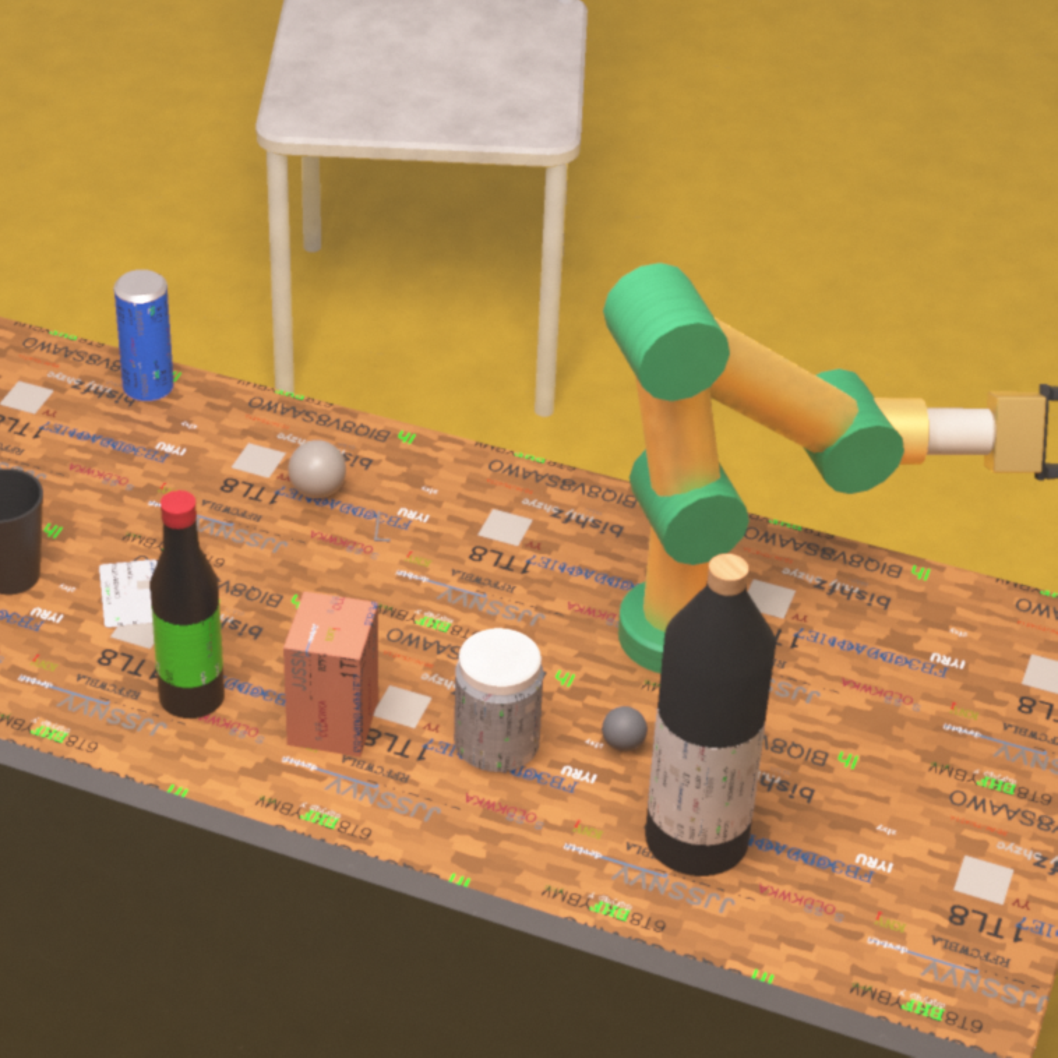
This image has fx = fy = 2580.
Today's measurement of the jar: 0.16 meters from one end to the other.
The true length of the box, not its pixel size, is 0.18 meters.
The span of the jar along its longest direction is 0.16 meters.
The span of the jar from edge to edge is 0.09 meters.
